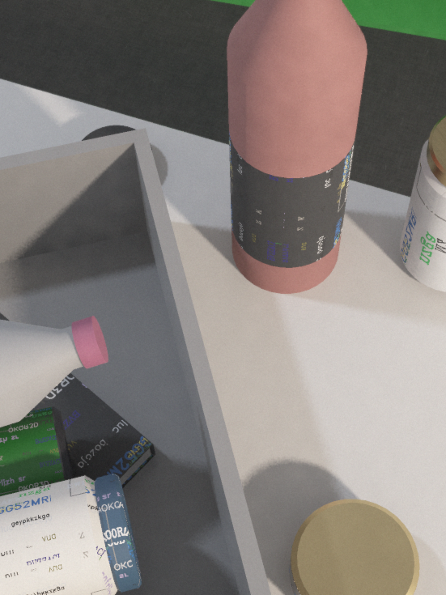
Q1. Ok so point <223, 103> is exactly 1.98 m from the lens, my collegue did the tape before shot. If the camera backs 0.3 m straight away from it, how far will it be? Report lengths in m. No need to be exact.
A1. 2.28 m

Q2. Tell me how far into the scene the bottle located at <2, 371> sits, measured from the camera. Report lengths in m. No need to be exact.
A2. 0.6 m

